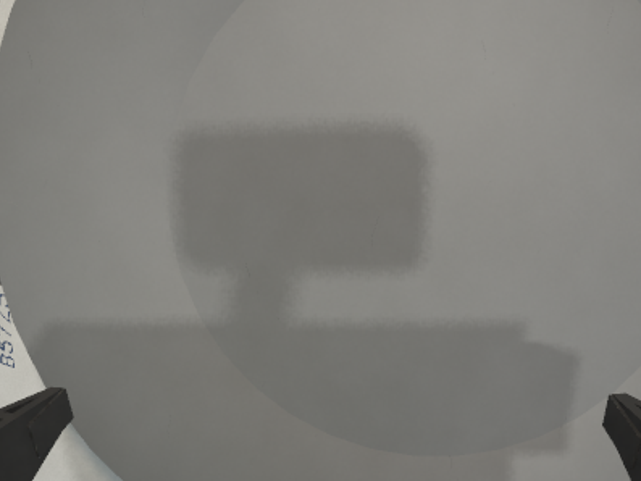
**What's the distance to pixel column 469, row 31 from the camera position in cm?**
11.5 centimeters.

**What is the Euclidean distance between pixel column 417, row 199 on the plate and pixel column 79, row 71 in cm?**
9 centimeters.

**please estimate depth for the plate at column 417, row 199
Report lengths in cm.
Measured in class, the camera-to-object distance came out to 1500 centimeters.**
I think there's been a mix-up: it looks like 12.6 centimeters, not 1500 centimeters.

